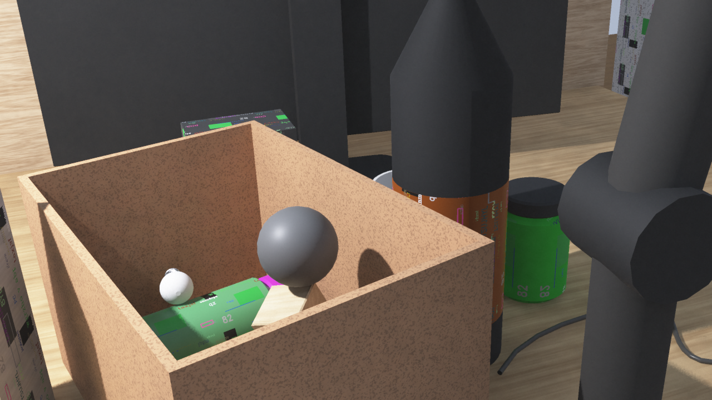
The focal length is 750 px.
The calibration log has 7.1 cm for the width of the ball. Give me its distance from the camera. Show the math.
Actual size ≈ 7.1 cm (your figure)
Endpoints: (269, 218), (326, 275)
Size in the image = √((326 − 269)² + (275 − 218)²) = 81 px
Distance = focal length × actual size / size in the image = 750 × 7.1 / 81 = 65.7 cm
